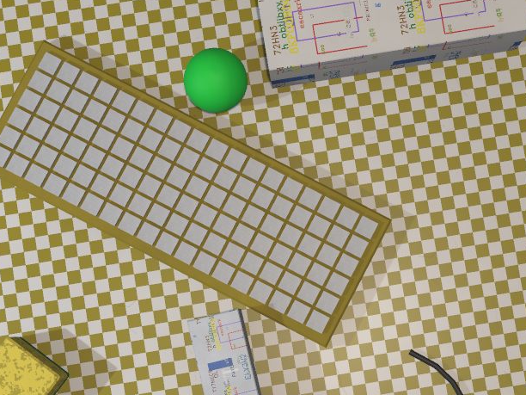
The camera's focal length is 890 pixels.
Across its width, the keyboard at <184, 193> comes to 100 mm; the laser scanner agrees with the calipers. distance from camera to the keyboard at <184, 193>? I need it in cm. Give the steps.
Physical size = 10.0 cm (as stated)
Edges: (150, 255), (216, 129)
Size in pixels = √((216 - 150)² + (255 - 129)²) = 142 px
Depth = focal length · physical size / size in pixels = 890 · 10.0 / 142 = 62.7 cm
